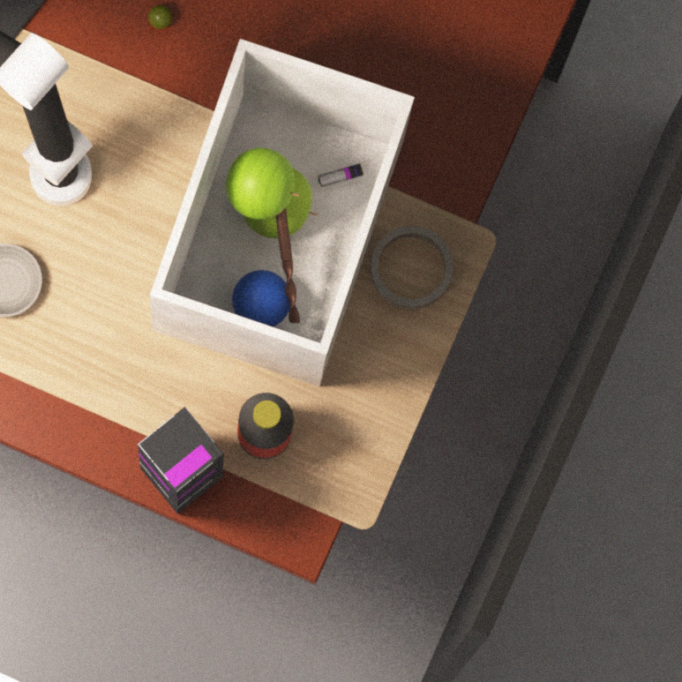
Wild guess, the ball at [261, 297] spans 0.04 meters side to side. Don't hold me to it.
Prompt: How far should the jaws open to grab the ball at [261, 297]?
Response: Approximately 0.07 meters.

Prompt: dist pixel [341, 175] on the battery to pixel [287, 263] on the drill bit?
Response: Approximately 0.15 meters.

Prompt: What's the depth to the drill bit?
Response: Approximately 4.3 meters.

